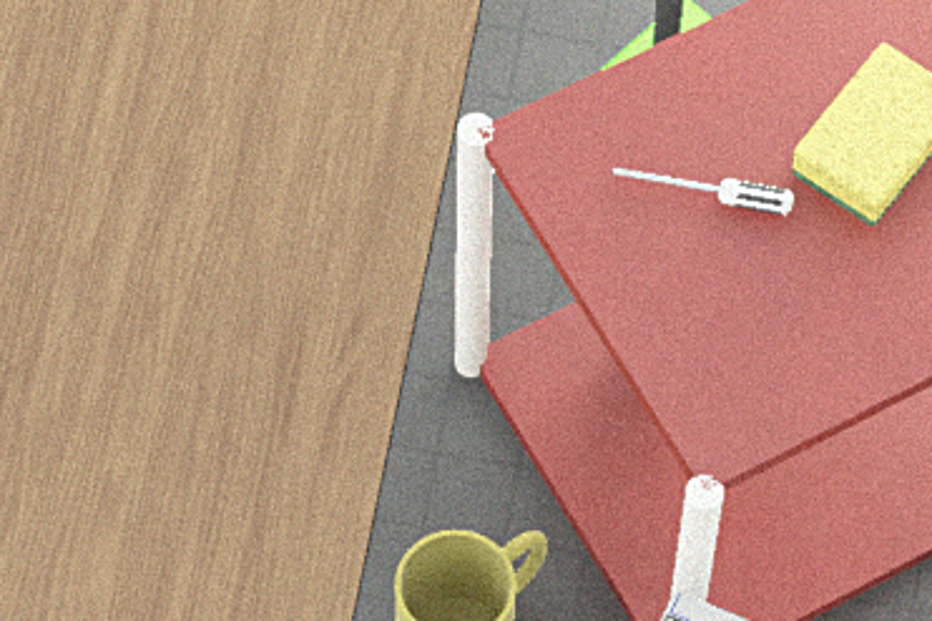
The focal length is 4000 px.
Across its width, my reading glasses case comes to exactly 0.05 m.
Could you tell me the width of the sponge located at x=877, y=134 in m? Around 0.06 m across.
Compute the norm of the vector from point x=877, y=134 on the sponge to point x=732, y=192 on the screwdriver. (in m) I get 0.09 m.
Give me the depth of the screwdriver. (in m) About 2.22 m from the camera.
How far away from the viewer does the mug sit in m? It's roughly 2.44 m from the lens.
